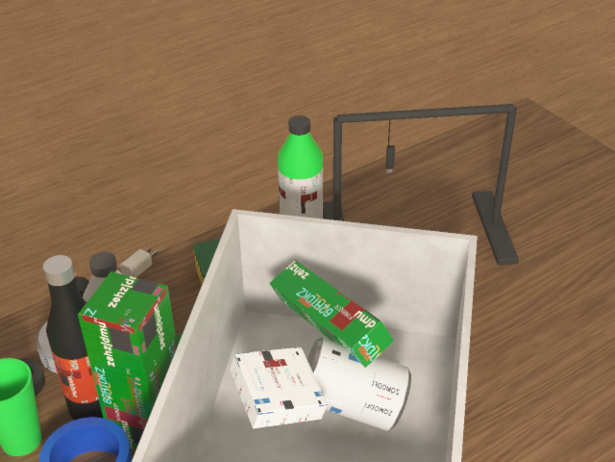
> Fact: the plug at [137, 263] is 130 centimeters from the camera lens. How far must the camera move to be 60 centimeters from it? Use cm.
70
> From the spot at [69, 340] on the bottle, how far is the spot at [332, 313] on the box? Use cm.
30
